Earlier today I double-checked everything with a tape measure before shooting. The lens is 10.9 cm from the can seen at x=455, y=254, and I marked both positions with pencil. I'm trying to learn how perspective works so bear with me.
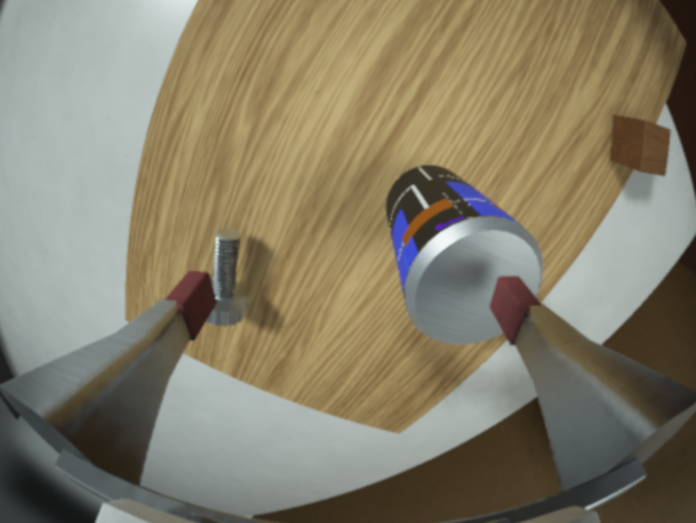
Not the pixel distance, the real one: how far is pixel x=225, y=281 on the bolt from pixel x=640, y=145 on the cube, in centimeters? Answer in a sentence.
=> It comes to 36.2 cm.
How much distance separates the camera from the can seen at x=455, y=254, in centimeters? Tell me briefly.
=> 10.9 cm.
